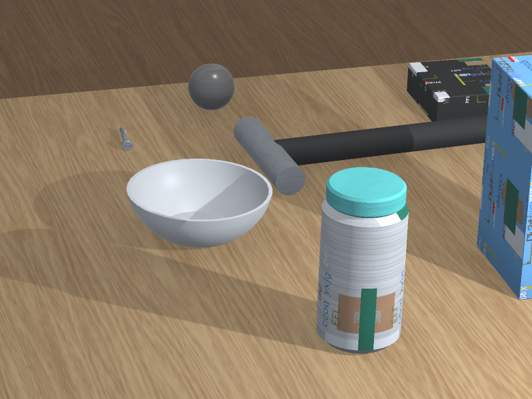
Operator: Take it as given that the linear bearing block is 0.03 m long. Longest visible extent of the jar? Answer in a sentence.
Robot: The overall length of the jar works out to 0.14 m.
